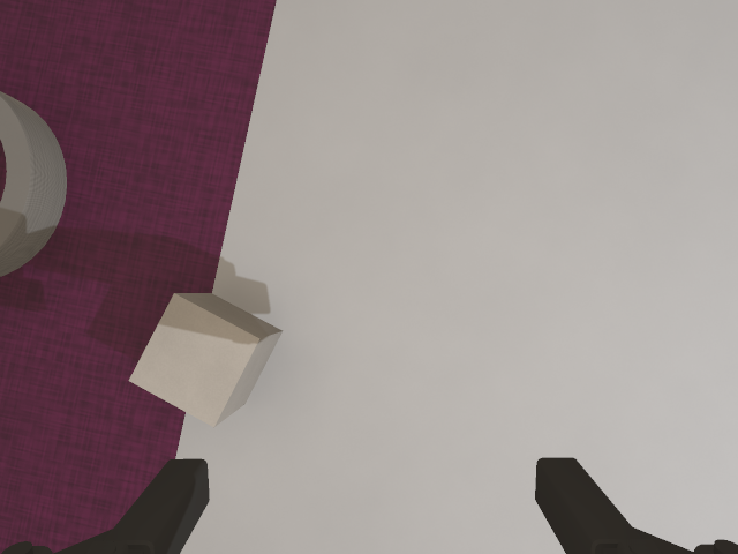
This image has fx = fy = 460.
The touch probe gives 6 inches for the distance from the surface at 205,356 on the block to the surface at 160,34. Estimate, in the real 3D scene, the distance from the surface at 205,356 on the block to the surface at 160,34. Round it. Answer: 6 inches.
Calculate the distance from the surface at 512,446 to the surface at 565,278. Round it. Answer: 3 inches.
